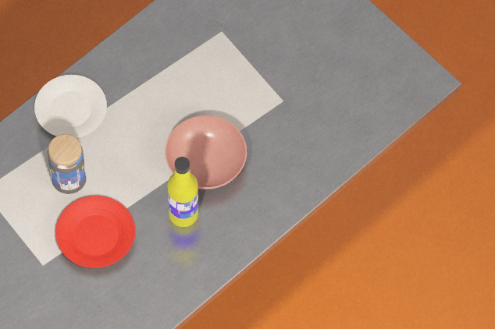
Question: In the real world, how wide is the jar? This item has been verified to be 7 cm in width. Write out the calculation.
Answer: Physical size ≈ 7.0 cm, as given
Answer: 7.0 cm
